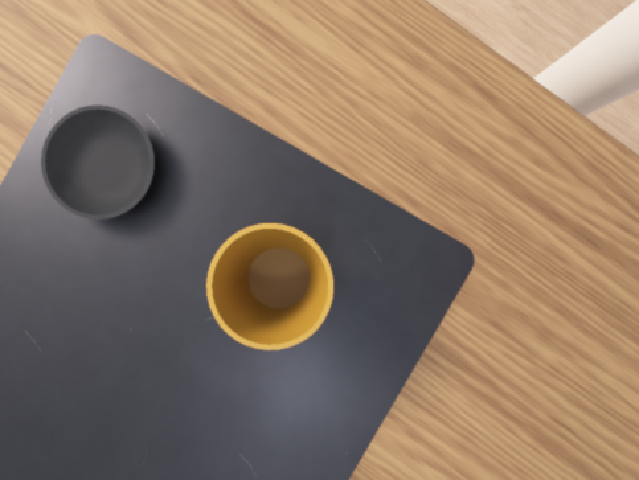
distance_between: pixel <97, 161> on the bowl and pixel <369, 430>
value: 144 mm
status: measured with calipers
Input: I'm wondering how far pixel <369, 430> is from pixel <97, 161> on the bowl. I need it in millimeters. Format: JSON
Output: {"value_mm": 144}
